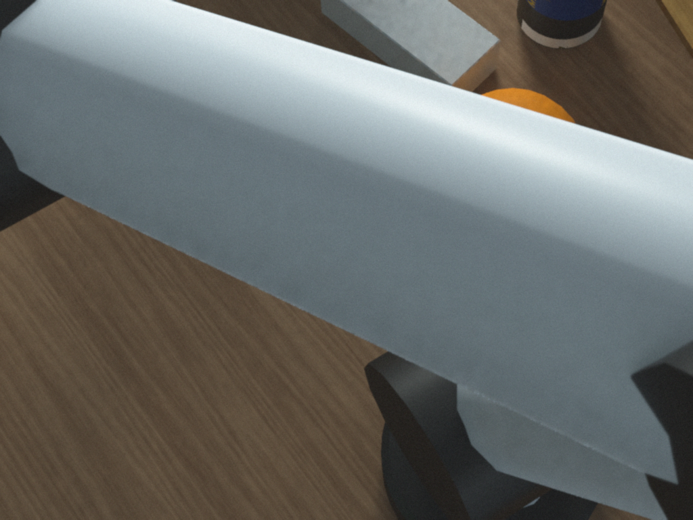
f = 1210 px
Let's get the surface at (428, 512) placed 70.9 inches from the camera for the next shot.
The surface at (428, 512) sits 23.8 inches from the camera.
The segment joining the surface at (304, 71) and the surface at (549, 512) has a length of 14.2 inches.
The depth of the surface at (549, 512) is 23.7 inches.
